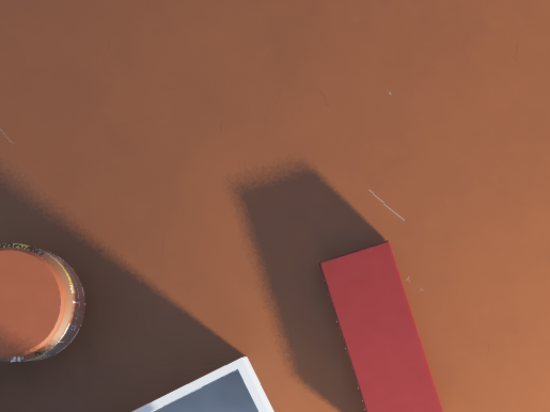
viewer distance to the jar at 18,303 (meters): 1.96
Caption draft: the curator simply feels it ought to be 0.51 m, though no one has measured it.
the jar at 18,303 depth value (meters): 1.96
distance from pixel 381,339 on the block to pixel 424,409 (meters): 0.05
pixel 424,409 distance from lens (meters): 2.05
